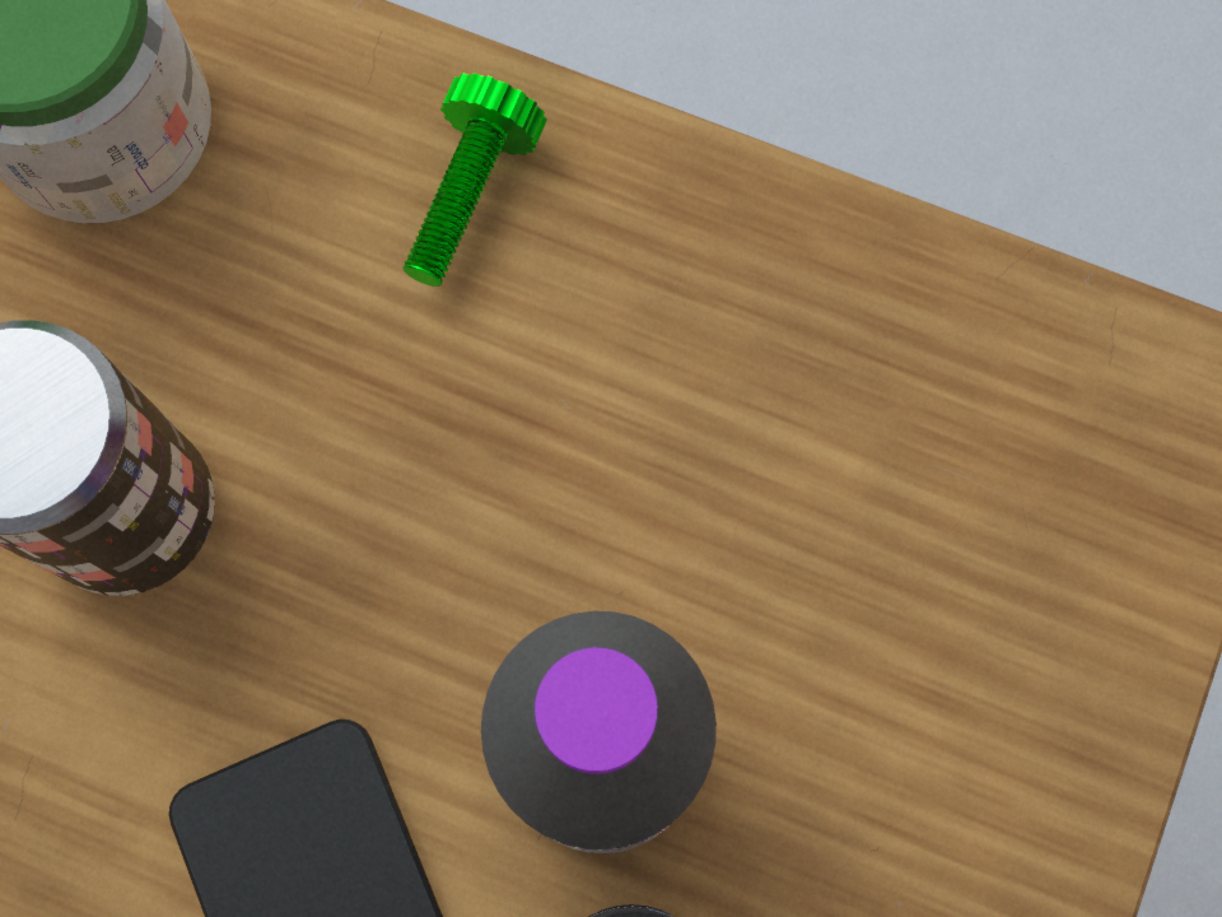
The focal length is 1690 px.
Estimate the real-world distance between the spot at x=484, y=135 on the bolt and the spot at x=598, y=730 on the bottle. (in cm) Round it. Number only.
28
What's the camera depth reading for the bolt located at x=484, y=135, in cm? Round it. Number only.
62
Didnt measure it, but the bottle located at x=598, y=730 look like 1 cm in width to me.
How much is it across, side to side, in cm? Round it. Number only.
6
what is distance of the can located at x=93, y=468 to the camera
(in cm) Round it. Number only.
50
